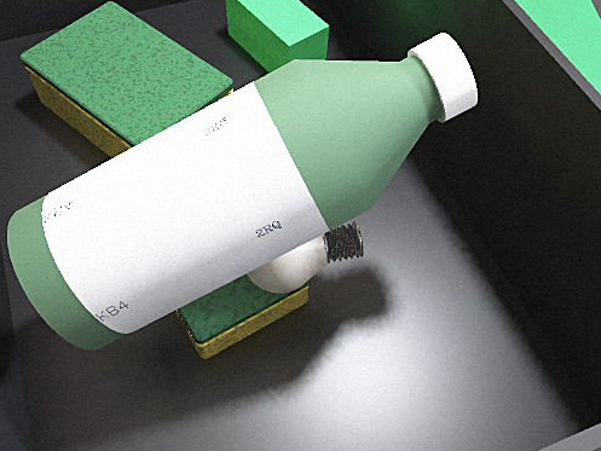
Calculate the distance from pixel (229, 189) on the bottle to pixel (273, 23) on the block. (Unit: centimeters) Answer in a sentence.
The direct distance between pixel (229, 189) on the bottle and pixel (273, 23) on the block works out to 20.3 cm.
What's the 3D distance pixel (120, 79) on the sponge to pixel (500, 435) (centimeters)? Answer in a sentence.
The vector from pixel (120, 79) on the sponge to pixel (500, 435) has a length of 27.5 cm.
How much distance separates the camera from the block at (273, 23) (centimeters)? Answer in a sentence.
Relative to the camera, the block at (273, 23) sits at a depth of 36.1 cm.
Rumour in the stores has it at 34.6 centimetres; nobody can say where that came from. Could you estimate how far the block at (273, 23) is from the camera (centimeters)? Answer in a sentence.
The depth of the block at (273, 23) is 36.1 cm.
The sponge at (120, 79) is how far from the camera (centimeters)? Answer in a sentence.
The camera is separated from the sponge at (120, 79) by 32.8 cm.
